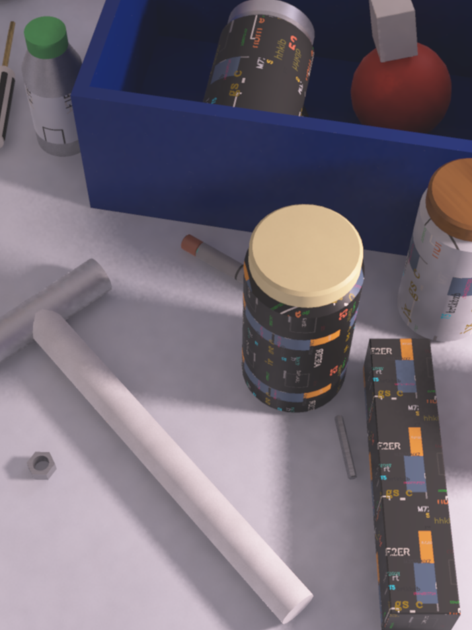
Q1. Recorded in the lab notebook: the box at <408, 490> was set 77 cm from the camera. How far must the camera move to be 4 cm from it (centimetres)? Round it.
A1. 73 cm.

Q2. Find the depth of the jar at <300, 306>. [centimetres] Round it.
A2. 73 cm.

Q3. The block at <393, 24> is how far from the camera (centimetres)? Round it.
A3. 92 cm.

